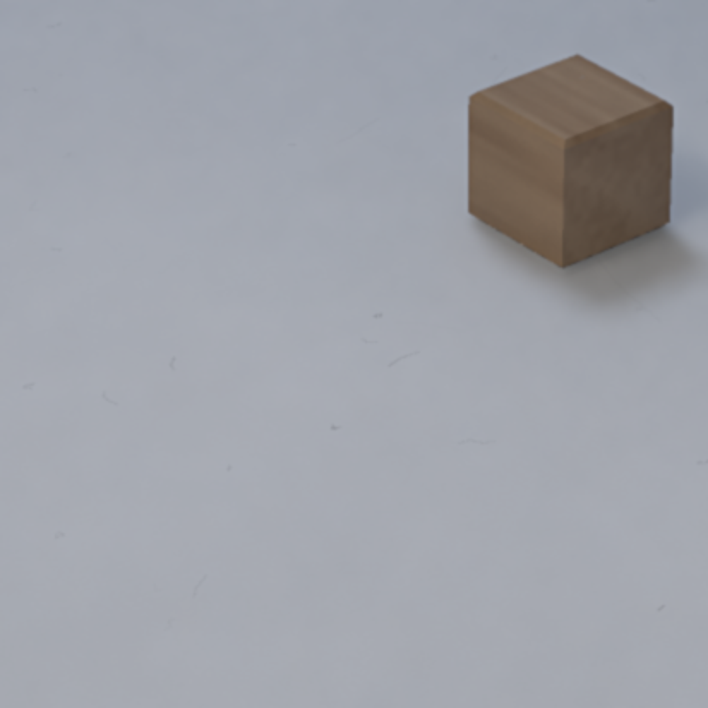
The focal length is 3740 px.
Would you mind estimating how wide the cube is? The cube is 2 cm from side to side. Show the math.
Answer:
Real span ≈ 2.0 cm (given)
There's nothing to calculate: the width is 2.0 cm.
